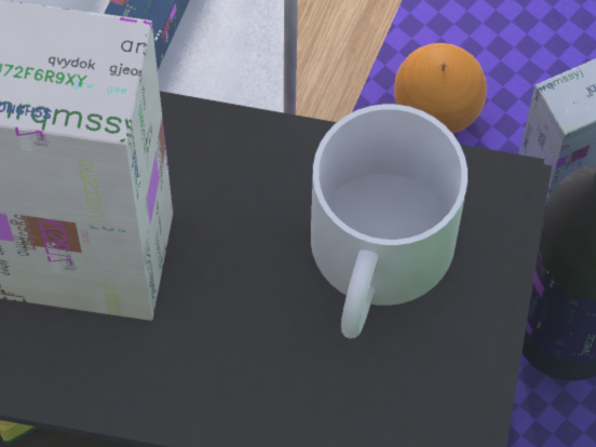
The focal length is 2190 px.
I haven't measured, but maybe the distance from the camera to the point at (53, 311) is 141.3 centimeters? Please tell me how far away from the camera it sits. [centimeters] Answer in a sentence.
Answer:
It's 118.6 centimeters away.
